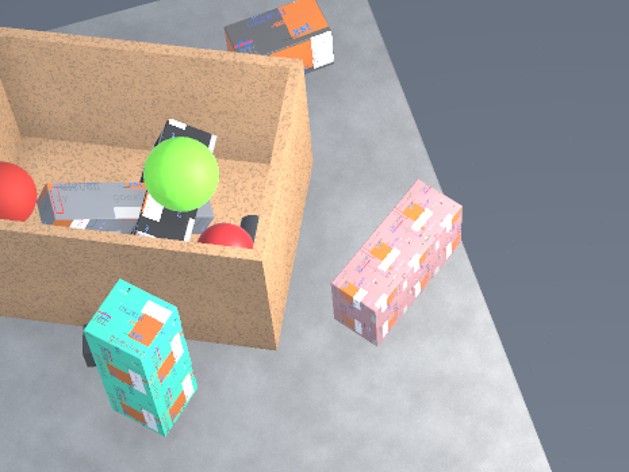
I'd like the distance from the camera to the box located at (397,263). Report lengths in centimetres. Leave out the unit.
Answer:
208
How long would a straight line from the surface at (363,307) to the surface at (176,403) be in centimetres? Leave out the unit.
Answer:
24
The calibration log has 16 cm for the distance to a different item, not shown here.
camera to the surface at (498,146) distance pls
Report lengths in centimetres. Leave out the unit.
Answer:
328
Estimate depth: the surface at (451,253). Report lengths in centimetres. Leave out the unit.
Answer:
218
